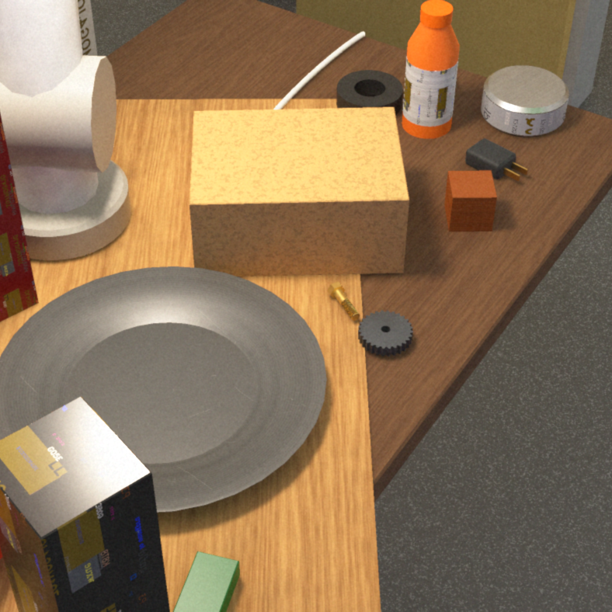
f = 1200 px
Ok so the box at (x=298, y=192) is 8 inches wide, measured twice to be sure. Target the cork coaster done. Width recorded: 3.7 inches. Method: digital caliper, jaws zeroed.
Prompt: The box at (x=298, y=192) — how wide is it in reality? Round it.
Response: 8 inches

